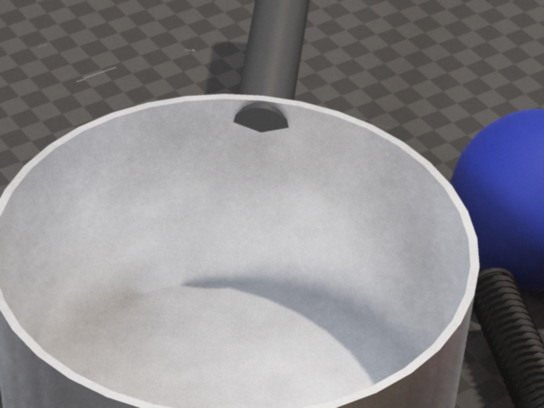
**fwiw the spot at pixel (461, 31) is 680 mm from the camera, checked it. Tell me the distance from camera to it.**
680 mm

